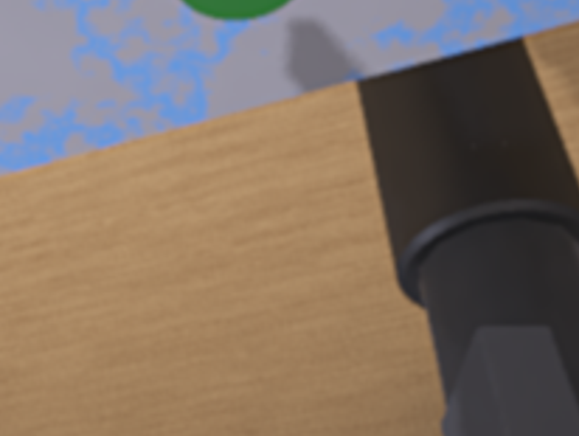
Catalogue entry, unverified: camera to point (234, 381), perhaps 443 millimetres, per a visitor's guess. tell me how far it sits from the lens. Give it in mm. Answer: around 2048 millimetres
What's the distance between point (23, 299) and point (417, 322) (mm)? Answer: around 748 millimetres
